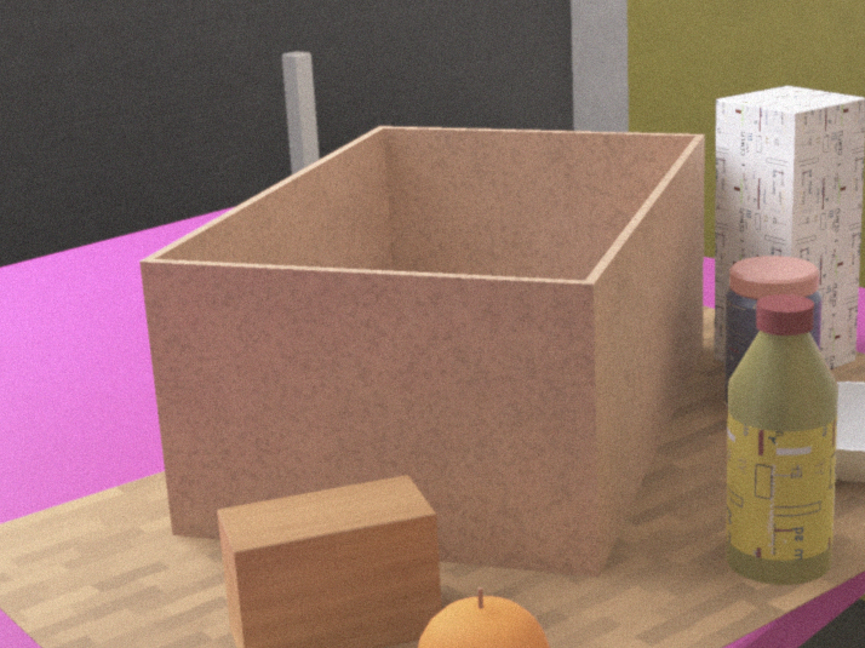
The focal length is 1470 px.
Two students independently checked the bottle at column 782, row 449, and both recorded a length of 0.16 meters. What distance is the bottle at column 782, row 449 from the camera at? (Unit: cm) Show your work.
Actual span = 16.0 cm, as given
Edge pixels: (779, 584), (785, 295)
Span in pixels = √((785 − 779)² + (584 − 295)²) = 289 px
Depth = focal length × actual span / span in pixels = 1470 × 16.0 / 289 = 81.4 cm
